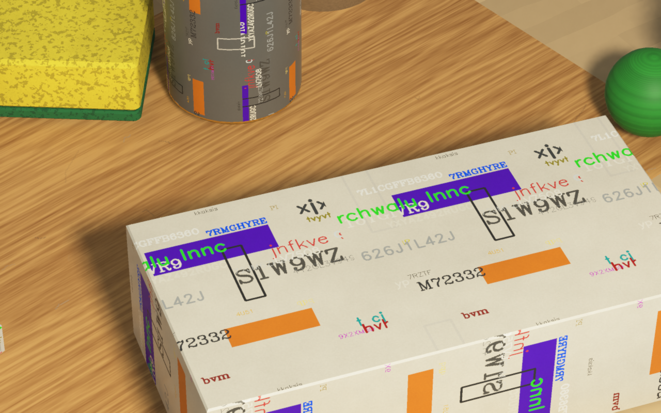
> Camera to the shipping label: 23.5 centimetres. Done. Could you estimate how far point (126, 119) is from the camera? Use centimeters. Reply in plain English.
Somewhere near 110.9 centimetres.
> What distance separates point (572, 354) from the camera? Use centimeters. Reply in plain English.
Its depth is about 93.3 centimetres.
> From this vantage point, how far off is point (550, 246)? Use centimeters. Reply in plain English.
It's roughly 95 centimetres from the lens.
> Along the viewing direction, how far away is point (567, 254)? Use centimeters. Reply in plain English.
I'd estimate 94.6 centimetres.
